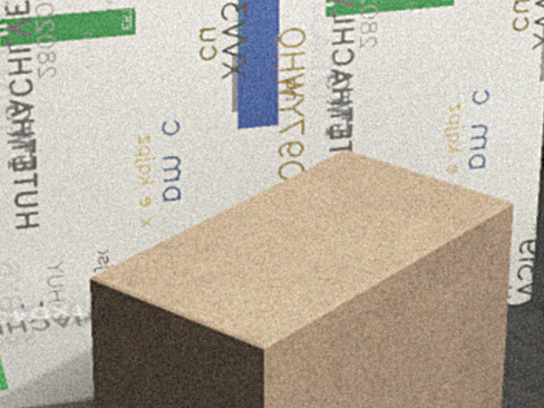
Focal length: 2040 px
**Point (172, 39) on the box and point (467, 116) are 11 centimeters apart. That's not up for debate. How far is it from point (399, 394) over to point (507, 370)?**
It comes to 10.7 centimeters.

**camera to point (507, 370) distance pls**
It's 69.9 centimeters away.

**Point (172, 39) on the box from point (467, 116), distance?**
11 centimeters

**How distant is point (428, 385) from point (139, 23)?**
I get 15.1 centimeters.

